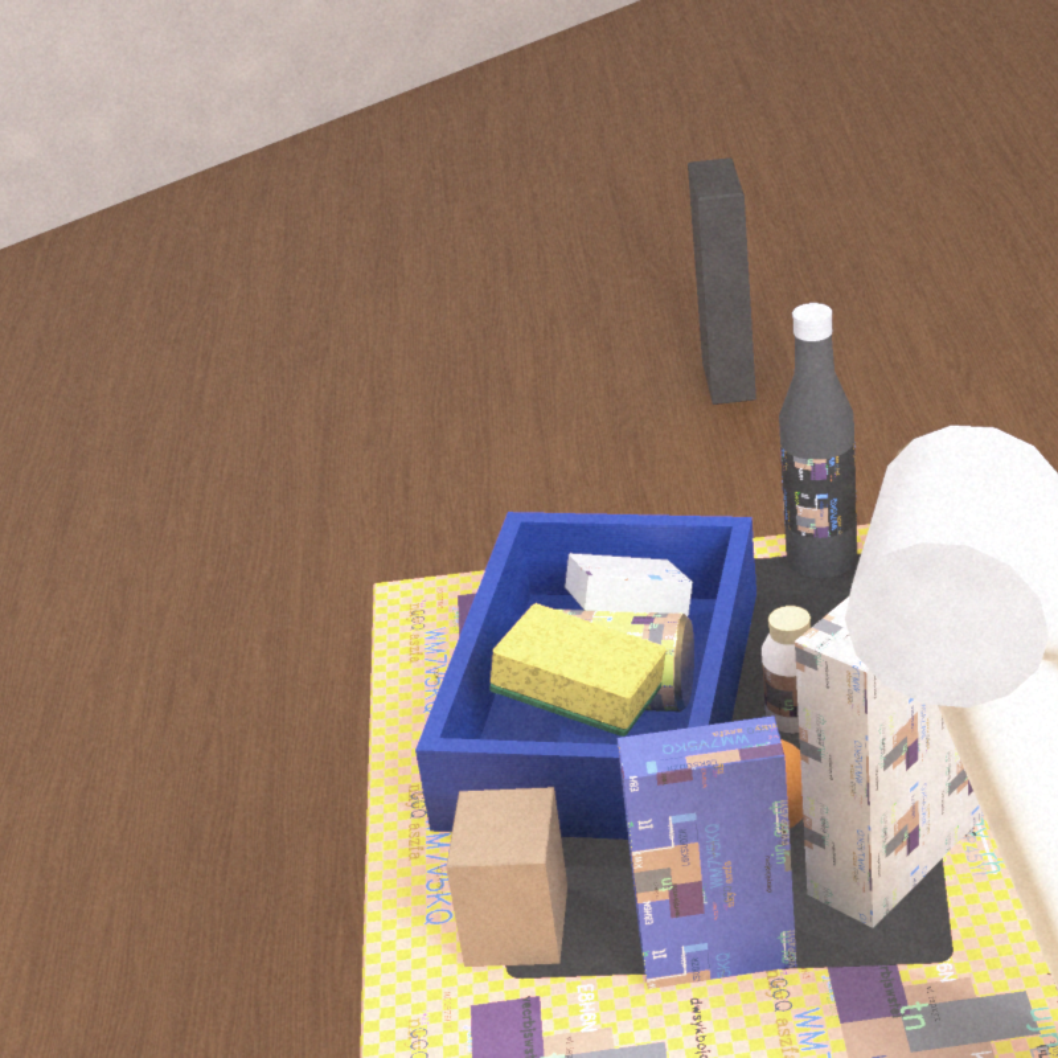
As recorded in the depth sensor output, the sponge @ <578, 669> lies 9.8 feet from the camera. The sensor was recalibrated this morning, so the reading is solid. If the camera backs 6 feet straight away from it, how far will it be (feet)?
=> 15.8 feet
